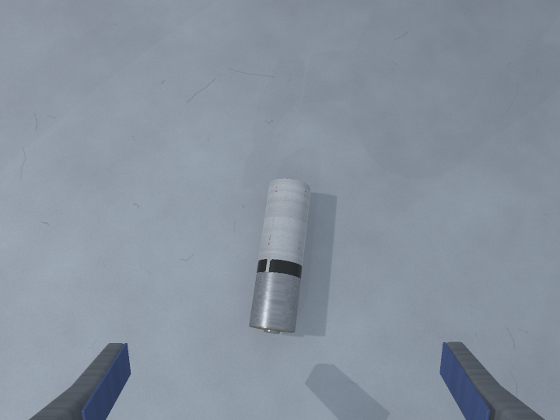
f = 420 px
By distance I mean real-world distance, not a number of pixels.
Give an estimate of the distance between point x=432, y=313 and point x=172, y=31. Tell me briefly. It's about 21.2 cm.
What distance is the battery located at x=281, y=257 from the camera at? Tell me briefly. About 18.7 cm from the camera.
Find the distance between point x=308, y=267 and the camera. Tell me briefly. Point x=308, y=267 sits about 20.8 cm away.
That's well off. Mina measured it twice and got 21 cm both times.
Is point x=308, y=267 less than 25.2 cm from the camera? yes
